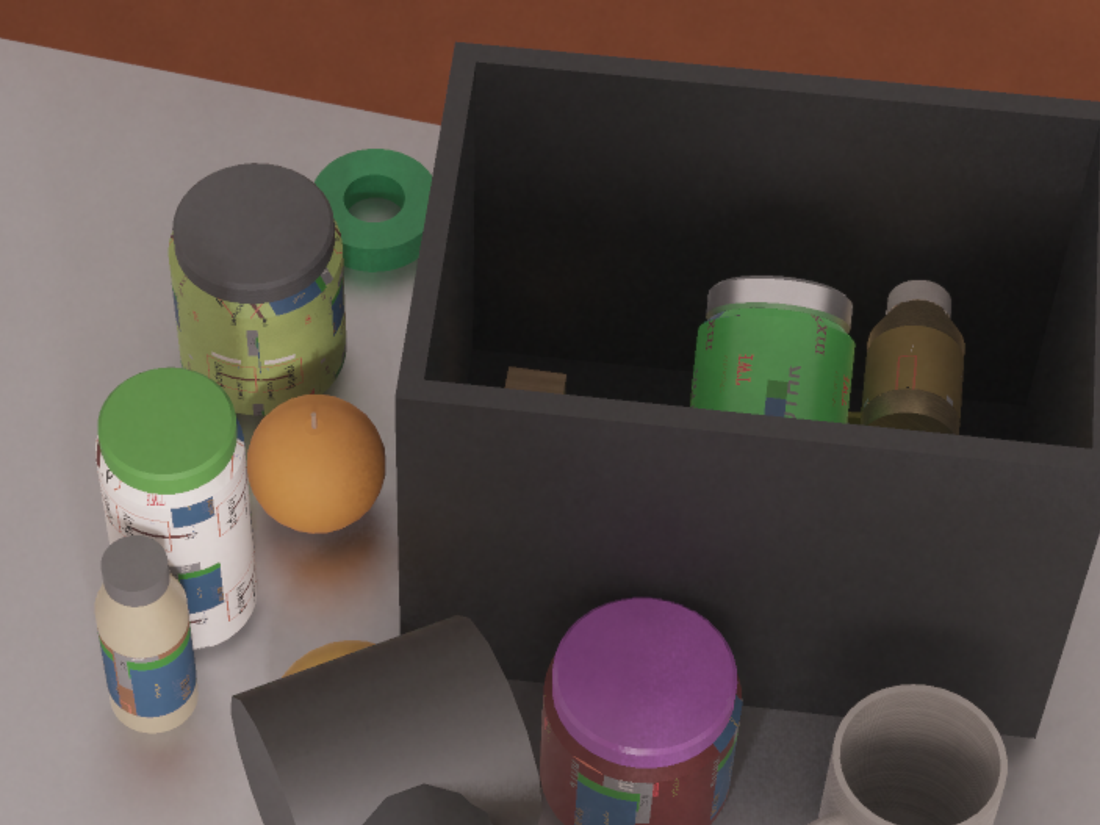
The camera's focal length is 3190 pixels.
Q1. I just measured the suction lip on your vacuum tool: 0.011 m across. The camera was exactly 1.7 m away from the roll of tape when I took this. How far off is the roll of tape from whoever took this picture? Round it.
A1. 1.7 m

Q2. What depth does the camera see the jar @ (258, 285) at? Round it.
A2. 1.5 m

